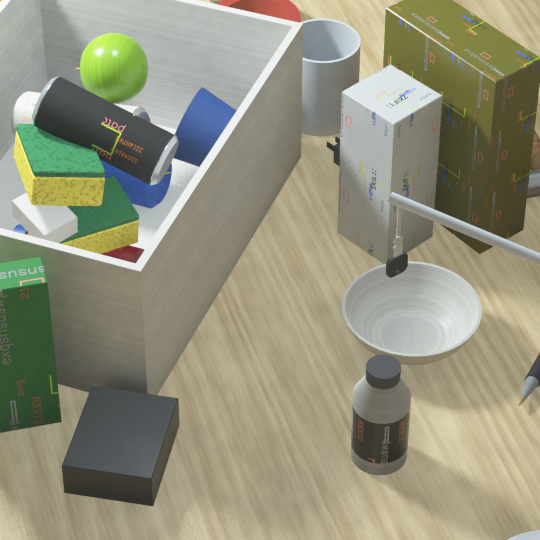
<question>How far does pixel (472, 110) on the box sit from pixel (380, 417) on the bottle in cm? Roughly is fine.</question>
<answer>34 cm</answer>
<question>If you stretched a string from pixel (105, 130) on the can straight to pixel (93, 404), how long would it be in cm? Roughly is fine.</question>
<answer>27 cm</answer>
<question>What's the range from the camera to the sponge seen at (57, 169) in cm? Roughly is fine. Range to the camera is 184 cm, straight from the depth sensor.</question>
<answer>184 cm</answer>
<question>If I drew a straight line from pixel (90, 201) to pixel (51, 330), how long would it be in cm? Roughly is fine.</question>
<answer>17 cm</answer>
